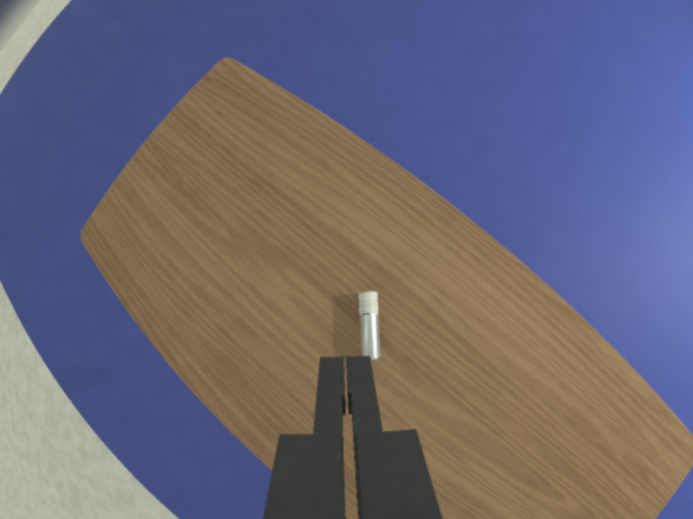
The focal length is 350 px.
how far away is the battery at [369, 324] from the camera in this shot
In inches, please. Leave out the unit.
10.1

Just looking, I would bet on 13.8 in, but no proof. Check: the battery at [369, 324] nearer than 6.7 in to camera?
no

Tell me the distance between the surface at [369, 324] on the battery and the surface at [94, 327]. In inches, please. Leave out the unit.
11.5

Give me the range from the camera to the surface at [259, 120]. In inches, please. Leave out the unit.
12.4

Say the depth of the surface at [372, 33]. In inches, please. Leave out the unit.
12.6

